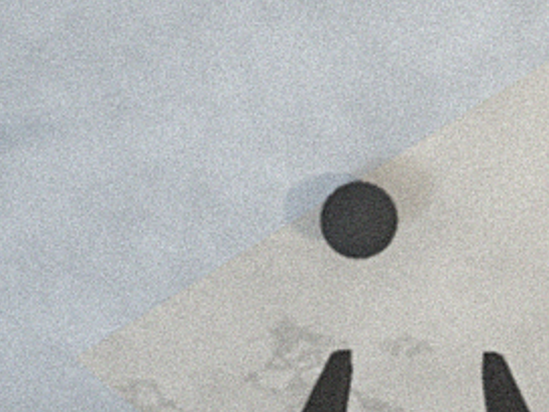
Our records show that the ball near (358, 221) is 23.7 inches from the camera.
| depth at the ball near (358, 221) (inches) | 23.7 |
